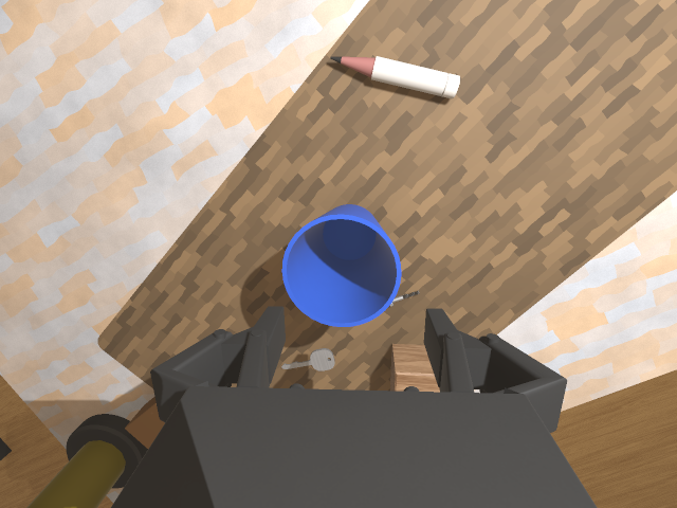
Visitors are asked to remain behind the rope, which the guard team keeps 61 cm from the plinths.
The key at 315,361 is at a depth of 39 cm.
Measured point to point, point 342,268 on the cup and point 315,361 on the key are 11 cm apart.
